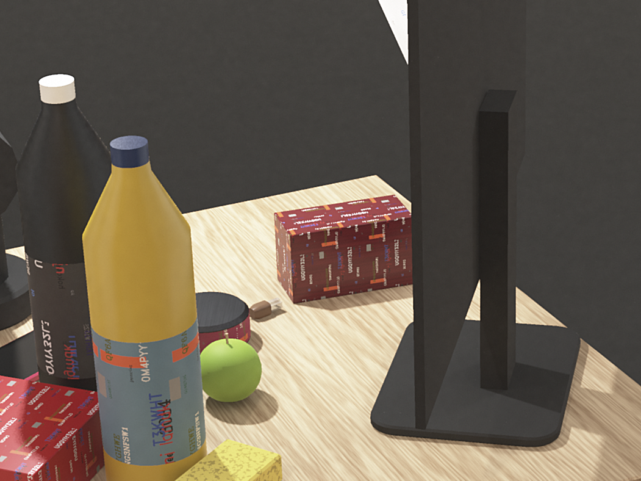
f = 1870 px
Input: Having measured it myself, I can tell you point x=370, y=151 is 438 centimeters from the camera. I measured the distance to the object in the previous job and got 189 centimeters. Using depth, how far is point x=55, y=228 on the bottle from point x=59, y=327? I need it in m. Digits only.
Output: 0.1
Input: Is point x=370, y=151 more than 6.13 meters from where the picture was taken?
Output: no
